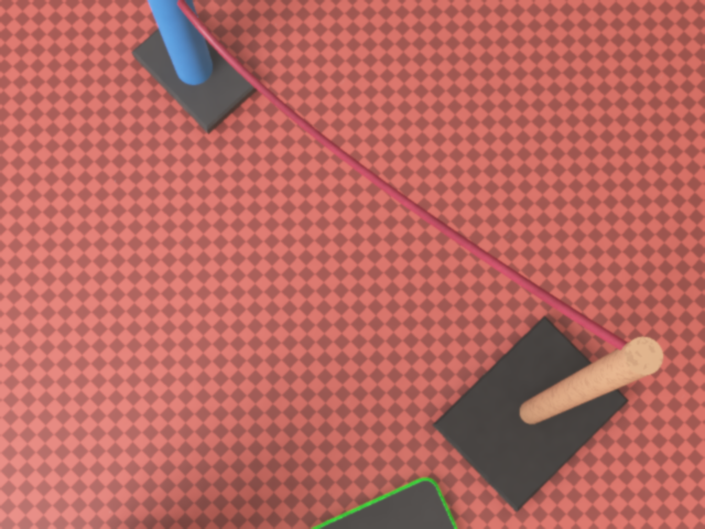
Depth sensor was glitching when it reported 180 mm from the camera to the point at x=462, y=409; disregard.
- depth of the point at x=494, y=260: 672 mm
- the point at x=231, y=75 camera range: 981 mm
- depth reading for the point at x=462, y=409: 936 mm
